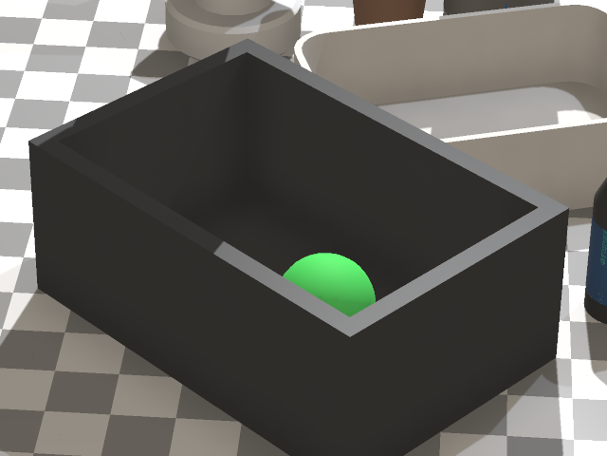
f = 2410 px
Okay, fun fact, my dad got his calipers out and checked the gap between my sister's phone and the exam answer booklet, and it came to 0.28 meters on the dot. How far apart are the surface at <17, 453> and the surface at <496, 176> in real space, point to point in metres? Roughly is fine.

0.4 meters

